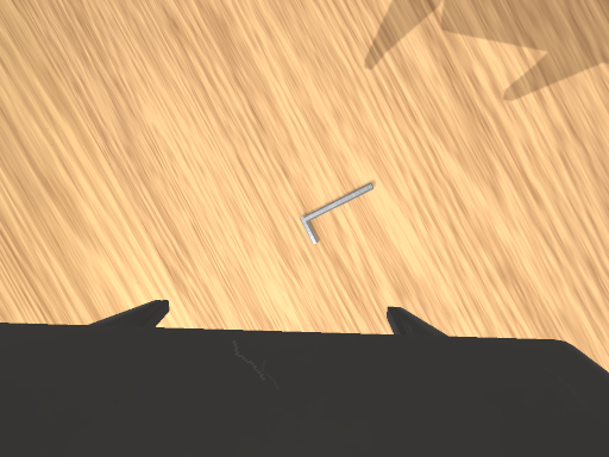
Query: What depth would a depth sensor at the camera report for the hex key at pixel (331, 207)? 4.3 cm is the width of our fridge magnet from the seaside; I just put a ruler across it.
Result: approx. 20.3 cm
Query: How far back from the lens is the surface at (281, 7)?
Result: approx. 19.4 cm
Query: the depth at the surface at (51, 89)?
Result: approx. 27.3 cm
